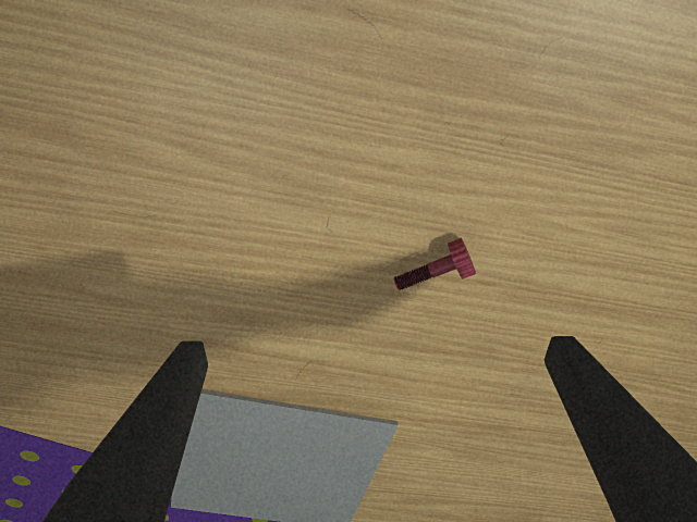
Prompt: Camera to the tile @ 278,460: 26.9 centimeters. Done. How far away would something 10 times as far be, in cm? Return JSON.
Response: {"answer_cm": 269}

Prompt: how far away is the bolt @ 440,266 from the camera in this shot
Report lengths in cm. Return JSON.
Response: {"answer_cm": 18.7}

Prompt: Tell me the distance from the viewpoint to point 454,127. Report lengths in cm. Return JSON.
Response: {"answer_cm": 16.7}

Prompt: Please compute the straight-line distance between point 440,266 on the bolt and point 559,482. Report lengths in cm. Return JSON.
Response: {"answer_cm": 17.8}

